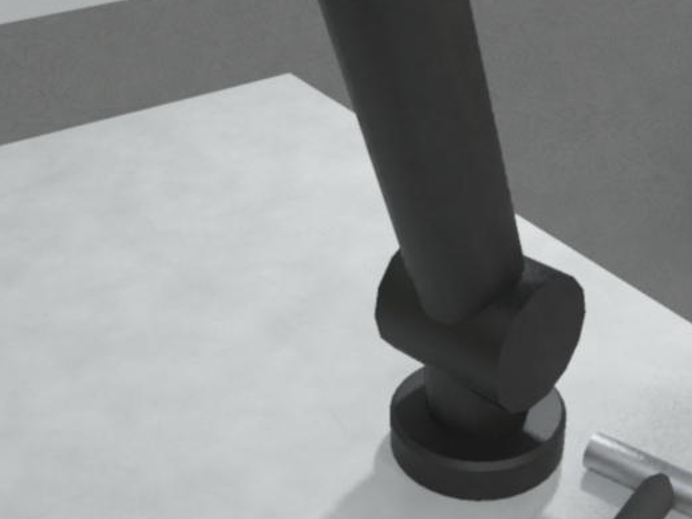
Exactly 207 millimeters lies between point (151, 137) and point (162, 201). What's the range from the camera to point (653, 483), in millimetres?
Depth: 817 millimeters.

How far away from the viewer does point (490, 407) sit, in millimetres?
The camera is 837 millimeters from point (490, 407).

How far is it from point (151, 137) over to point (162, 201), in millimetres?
It comes to 207 millimeters.

